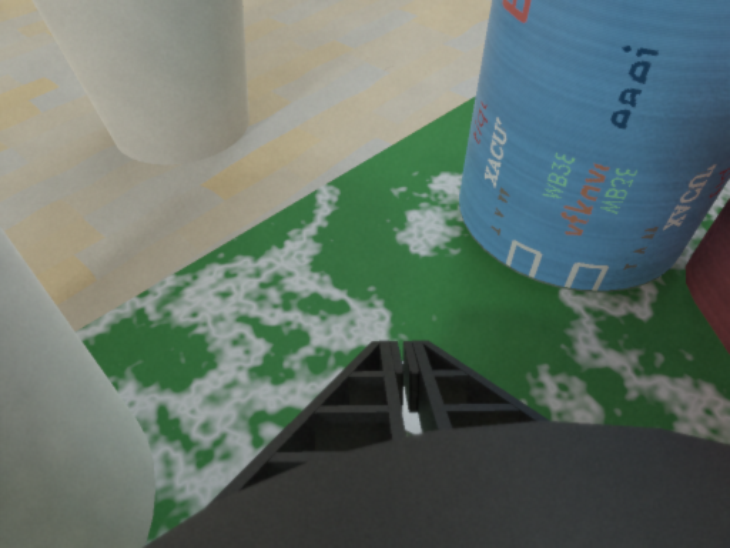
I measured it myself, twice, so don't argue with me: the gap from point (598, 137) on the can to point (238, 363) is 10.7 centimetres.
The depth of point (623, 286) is 15.6 centimetres.
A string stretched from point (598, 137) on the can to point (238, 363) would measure 10.7 centimetres.
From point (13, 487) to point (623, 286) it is 15.2 centimetres.
